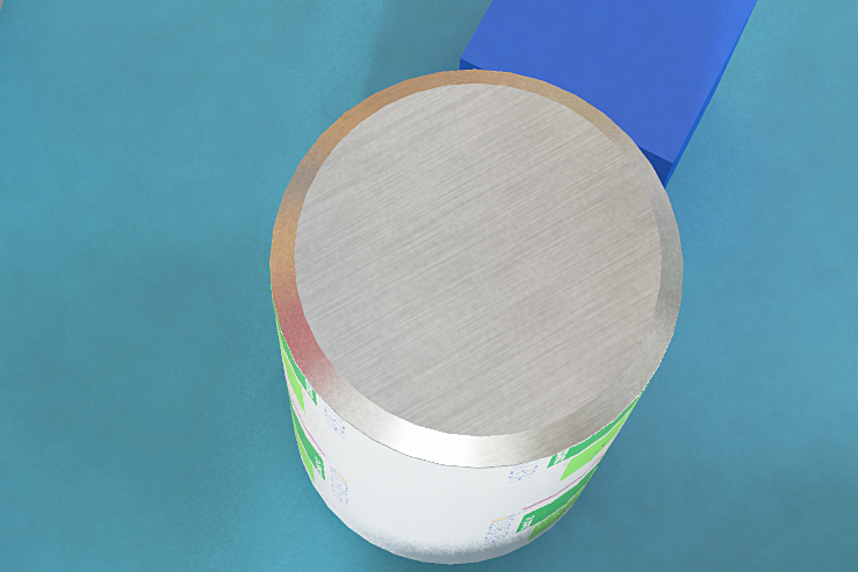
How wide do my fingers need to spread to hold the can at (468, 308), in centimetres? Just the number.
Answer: 6.5
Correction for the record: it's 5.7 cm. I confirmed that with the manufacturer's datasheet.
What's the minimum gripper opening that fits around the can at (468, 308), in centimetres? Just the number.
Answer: 5.7
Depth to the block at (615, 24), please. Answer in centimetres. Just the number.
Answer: 35.6
